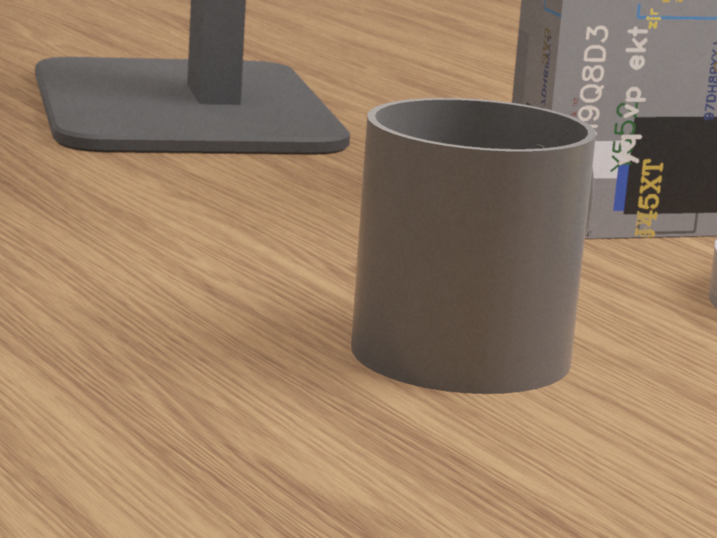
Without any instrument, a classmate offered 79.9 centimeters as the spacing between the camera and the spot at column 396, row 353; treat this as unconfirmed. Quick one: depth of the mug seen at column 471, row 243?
70.7 centimeters.
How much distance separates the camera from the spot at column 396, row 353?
73 centimeters.
